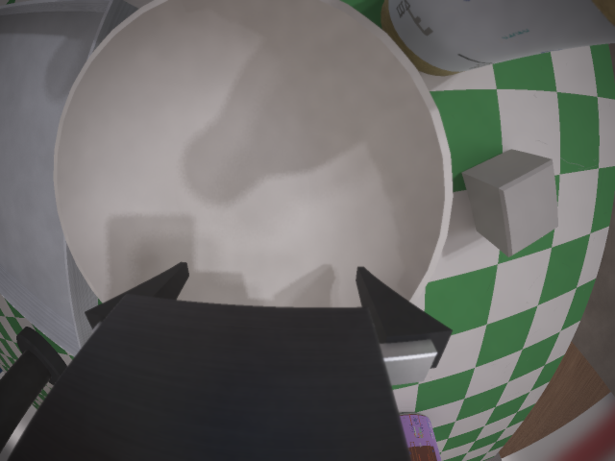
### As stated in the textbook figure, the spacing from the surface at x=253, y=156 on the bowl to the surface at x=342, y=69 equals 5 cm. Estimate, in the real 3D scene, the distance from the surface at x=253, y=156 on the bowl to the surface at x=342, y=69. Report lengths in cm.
5 cm

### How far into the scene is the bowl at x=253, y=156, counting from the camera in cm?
10.8 cm

